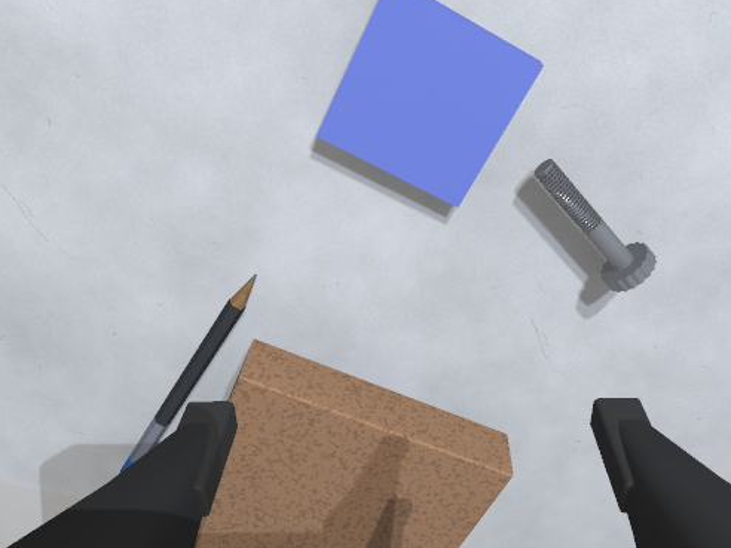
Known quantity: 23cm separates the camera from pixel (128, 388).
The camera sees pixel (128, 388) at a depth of 23cm.
